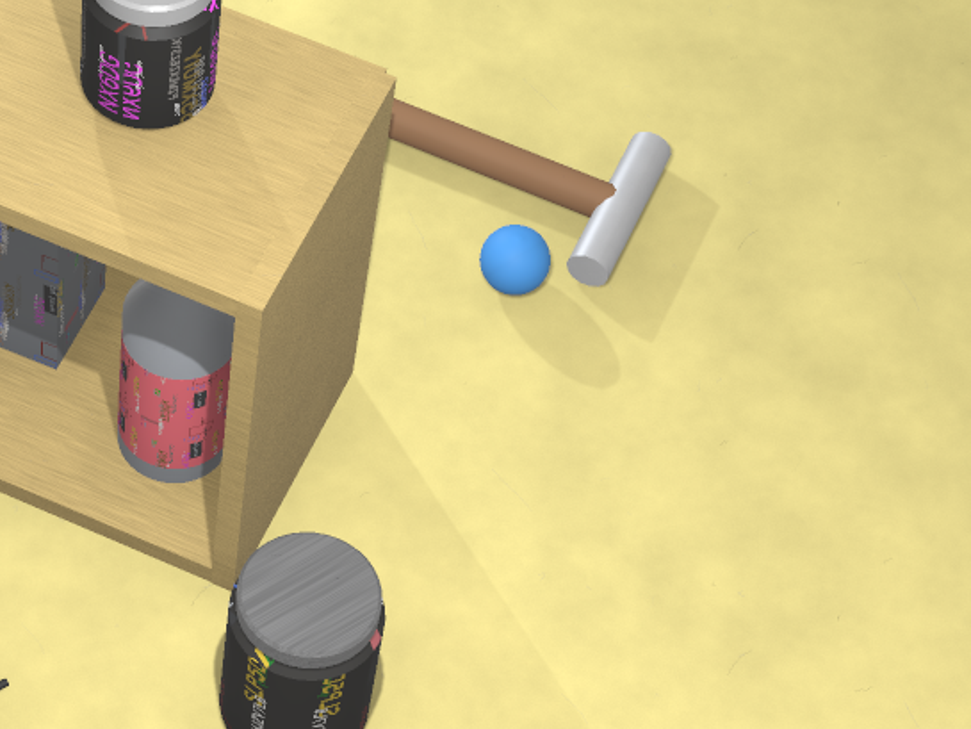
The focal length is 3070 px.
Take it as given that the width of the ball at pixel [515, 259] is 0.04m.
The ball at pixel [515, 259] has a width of 0.04m.
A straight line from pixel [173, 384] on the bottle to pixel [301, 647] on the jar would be 0.18m long.
